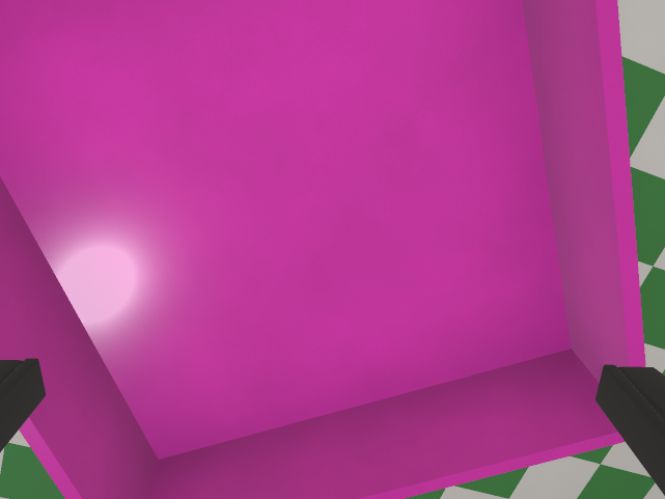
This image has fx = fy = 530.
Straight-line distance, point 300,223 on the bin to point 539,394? 4.9 inches
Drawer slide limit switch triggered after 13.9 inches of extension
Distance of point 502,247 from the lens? 8.6 inches
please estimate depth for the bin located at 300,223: 8.3 inches
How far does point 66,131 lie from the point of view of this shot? 7.6 inches
